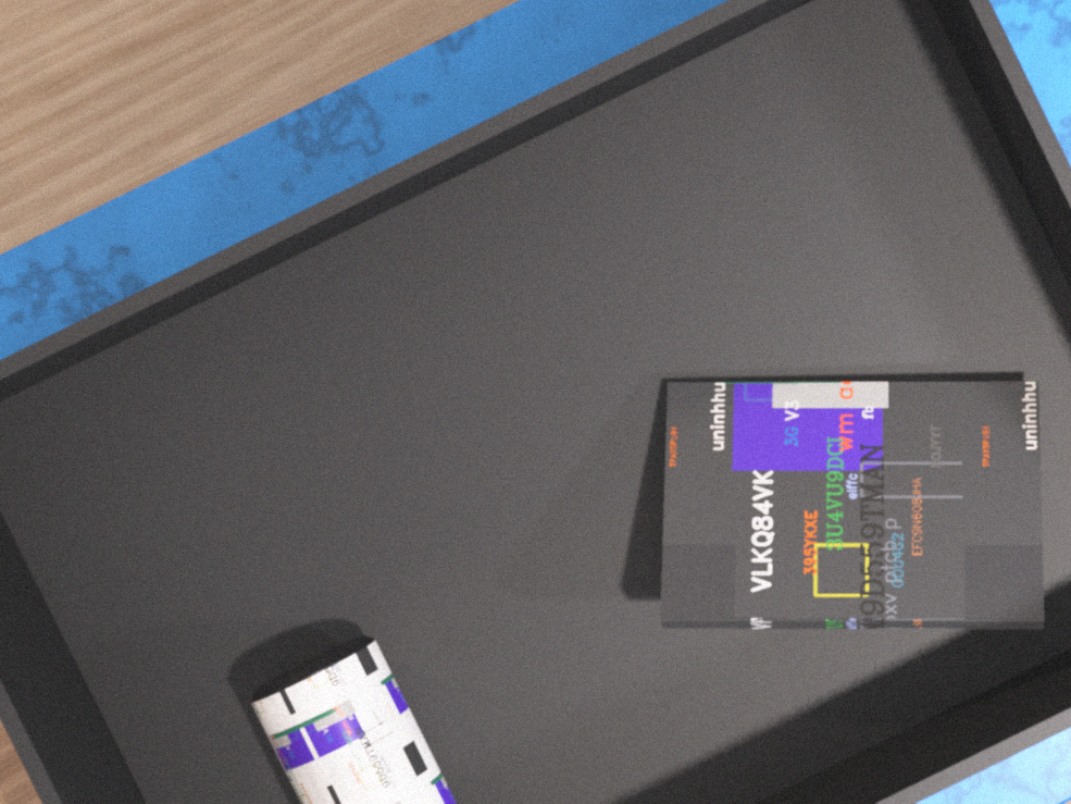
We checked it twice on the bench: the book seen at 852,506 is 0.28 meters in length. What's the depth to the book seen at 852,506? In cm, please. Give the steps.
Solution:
Actual size ≈ 28.0 cm (given)
Endpoints: (664, 505), (1041, 505)
Apparent size = 1041 − 664 = 377 px
Focal length ≈ 3190 px
Depth = focal length × actual size ÷ apparent size = 3190 × 28.0 ÷ 377 = 236.9 cm
